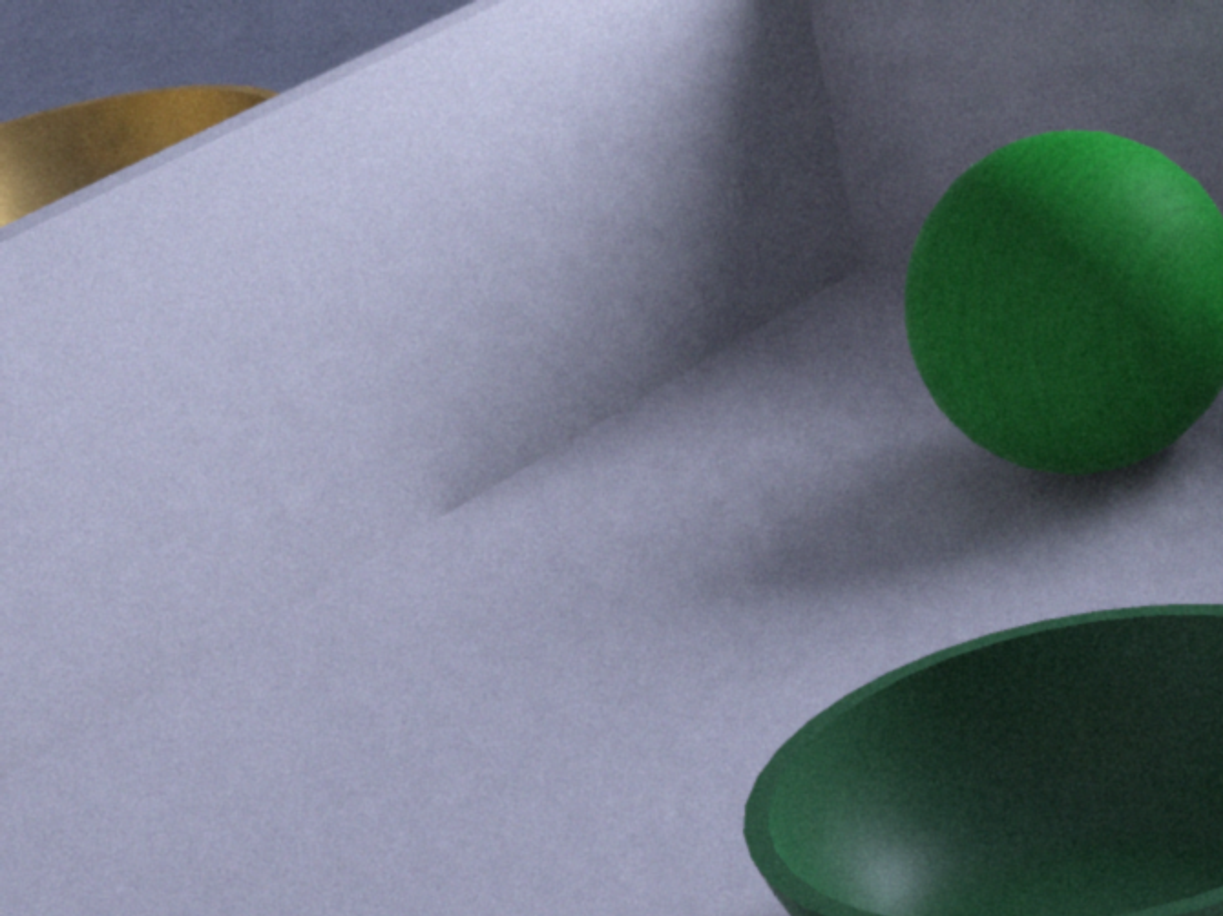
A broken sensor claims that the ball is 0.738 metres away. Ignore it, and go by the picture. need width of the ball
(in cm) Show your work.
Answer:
Depth ≈ 55.5 cm
Opposite edges: (952, 423), (1195, 180)
Size in the image = sqrt((1195 - 952)^2 + (423 - 180)^2) = 344 px
Focal length ≈ 3770 px
True size = depth * size in the image / focal length = 55.5 * 344 / 3770 = 5.1 cm
